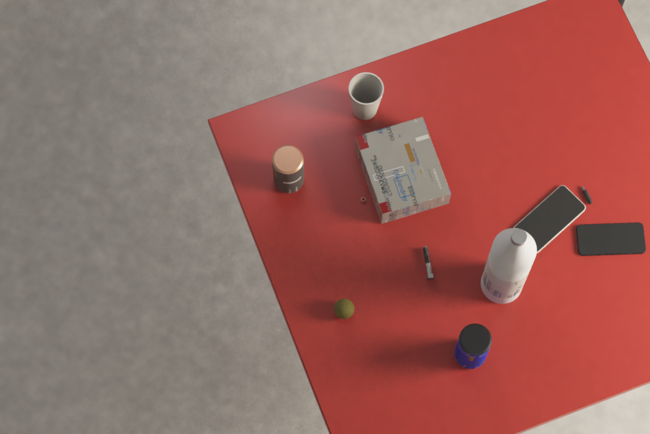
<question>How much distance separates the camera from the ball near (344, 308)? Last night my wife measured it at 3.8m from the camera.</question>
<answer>No need to estimate: it's 3.8m.</answer>
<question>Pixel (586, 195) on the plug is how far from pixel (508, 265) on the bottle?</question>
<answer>0.46m</answer>
